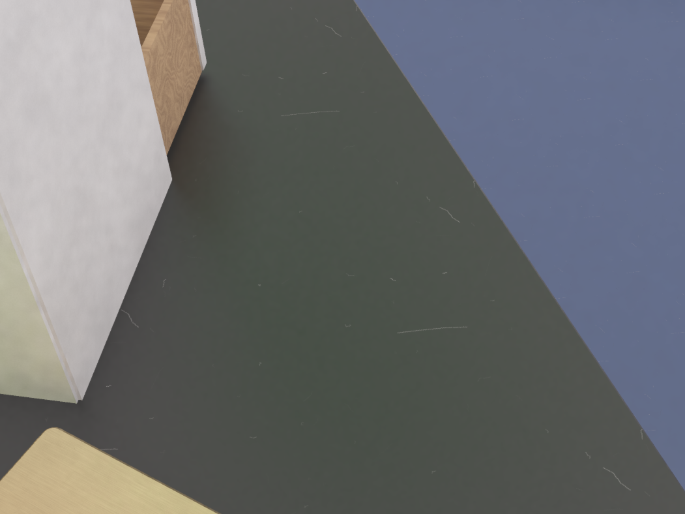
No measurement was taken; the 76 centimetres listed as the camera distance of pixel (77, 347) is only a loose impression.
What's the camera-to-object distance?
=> Around 86 centimetres.
